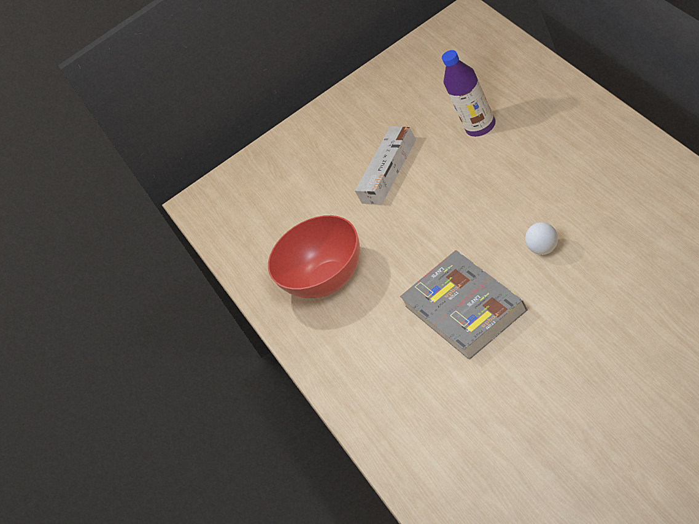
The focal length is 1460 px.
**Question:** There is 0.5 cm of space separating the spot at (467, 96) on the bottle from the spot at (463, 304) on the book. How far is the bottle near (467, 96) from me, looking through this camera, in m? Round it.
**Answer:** The camera is 2.8 metres from the bottle near (467, 96).

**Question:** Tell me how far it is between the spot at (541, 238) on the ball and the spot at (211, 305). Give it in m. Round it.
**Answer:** About 1.4 metres apart.

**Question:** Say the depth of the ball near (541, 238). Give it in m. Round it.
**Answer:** About 2.5 metres.

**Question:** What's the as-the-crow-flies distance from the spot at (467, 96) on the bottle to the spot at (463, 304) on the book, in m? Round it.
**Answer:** That 0.5 cm doesn't fit this picture. I'd estimate 0.5 metres.

